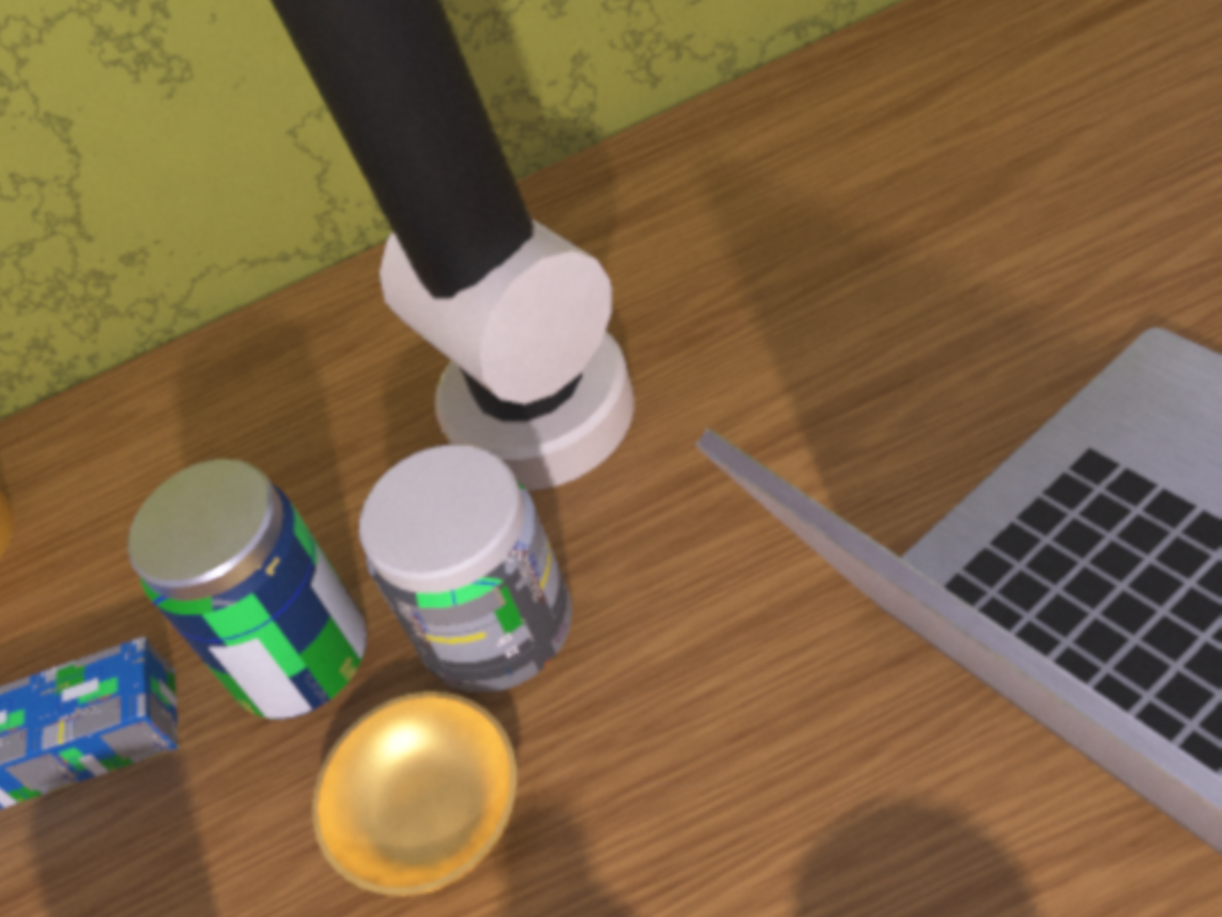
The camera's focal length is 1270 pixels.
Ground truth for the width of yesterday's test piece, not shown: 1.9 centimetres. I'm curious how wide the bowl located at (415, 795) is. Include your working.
Distance from the camera ~ 57.2 cm
Endpoints: (339, 871), (493, 717)
Apparent span = sqrt((493 - 339)**2 + (871 - 717)**2) = 218 px
Actual span = distance from the camera * apparent span / focal length = 57.2 * 218 / 1270 = 9.8 cm
